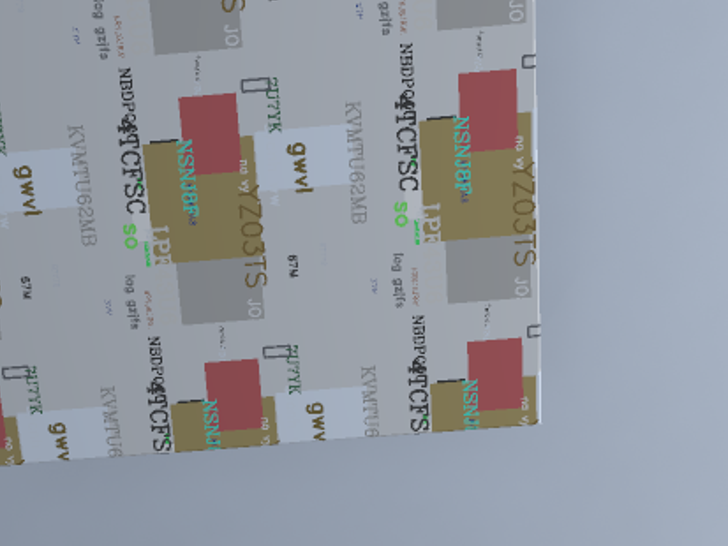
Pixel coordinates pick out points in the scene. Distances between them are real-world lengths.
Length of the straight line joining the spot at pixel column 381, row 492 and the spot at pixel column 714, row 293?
14.1 cm
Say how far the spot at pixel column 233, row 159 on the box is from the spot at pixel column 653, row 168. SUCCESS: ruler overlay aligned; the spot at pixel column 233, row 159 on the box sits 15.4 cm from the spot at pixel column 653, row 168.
15.4 cm
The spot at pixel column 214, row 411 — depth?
36.6 cm
